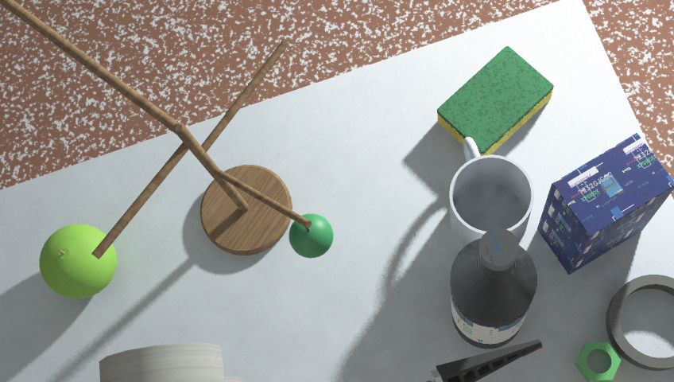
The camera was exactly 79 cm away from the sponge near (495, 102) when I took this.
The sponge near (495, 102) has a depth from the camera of 79 cm.
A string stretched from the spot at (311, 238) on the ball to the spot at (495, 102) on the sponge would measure 24 cm.
